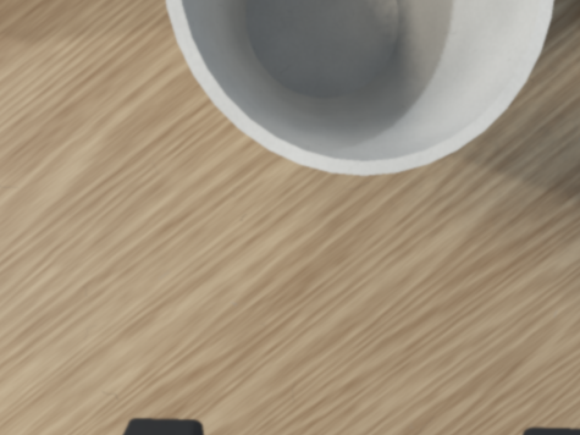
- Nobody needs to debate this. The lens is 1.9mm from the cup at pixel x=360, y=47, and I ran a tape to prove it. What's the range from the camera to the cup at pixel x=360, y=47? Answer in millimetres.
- I think there's been a mix-up: it looks like 249mm, not 1.9mm.
